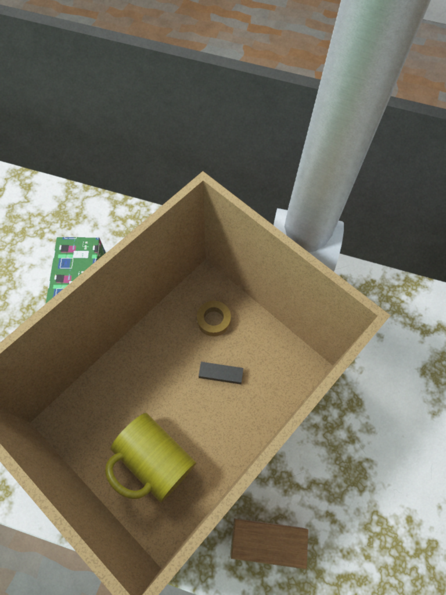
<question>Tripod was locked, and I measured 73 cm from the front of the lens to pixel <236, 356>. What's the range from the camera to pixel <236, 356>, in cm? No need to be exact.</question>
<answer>73 cm.</answer>
